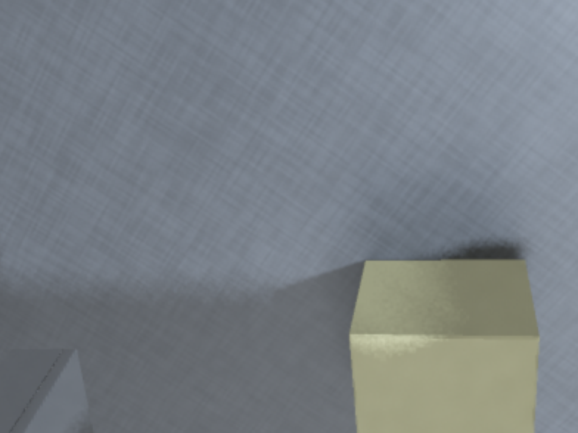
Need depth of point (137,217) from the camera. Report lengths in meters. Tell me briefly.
About 0.195 m.
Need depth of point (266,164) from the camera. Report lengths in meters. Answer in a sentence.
It's about 0.182 m away.
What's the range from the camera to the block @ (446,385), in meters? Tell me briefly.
Maybe 0.157 m.
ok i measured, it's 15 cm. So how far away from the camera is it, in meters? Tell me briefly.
0.15 m.
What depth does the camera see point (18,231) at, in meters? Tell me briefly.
Depth: 0.195 m.
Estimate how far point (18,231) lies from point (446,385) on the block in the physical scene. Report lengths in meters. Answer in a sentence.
It comes to 0.114 m.
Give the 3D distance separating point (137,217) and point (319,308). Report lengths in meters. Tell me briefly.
0.05 m
